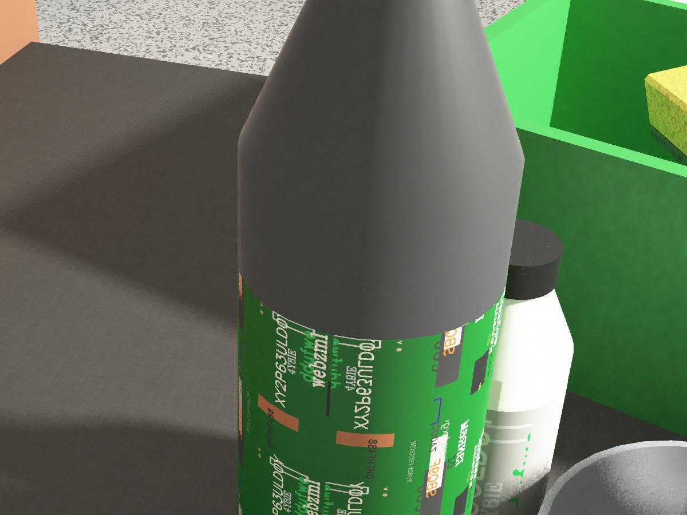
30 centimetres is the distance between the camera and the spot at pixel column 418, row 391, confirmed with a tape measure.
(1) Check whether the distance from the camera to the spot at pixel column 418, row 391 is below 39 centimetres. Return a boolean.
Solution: true
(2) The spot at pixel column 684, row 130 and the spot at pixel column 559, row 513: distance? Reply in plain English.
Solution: It comes to 19 centimetres.
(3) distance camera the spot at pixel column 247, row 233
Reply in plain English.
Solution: Depth: 30 centimetres.
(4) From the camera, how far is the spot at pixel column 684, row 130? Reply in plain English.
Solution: It's 49 centimetres away.
